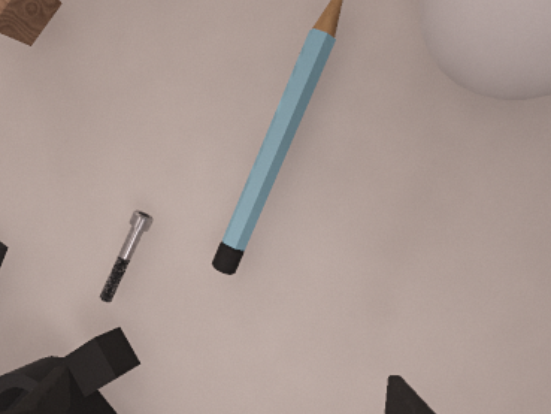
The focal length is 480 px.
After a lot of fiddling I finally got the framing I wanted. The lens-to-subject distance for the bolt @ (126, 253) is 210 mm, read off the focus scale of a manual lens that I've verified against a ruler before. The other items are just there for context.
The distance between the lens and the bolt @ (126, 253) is 210 mm.
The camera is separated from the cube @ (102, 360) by 199 mm.
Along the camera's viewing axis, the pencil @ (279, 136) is 190 mm out.
